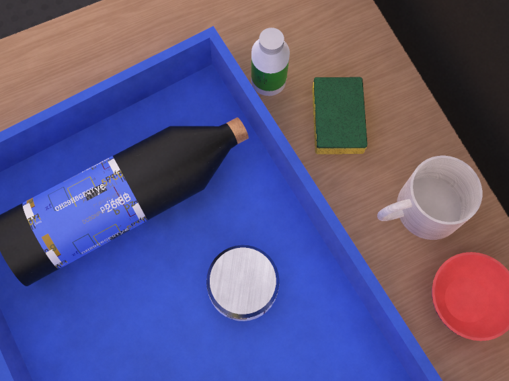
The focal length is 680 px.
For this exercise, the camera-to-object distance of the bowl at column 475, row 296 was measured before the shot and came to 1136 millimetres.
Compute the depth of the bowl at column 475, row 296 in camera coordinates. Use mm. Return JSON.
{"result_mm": 1136}
